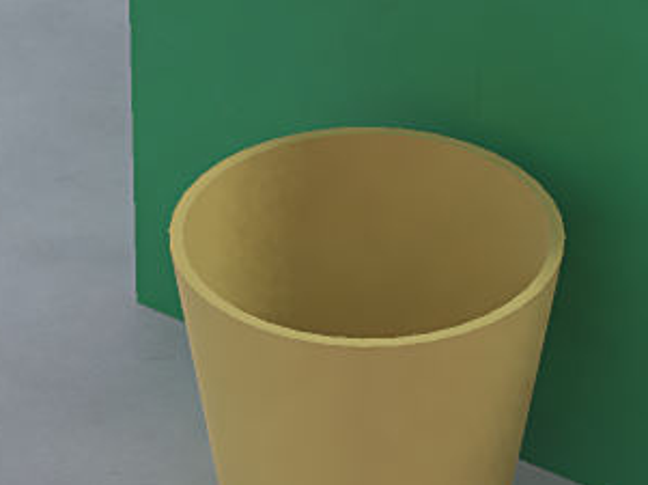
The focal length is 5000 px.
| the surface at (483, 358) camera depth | 112cm. |
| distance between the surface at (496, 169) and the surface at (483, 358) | 6cm. |
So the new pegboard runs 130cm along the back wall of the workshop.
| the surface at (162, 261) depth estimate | 127cm. |
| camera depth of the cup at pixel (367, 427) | 113cm. |
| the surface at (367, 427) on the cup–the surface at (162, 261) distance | 15cm. |
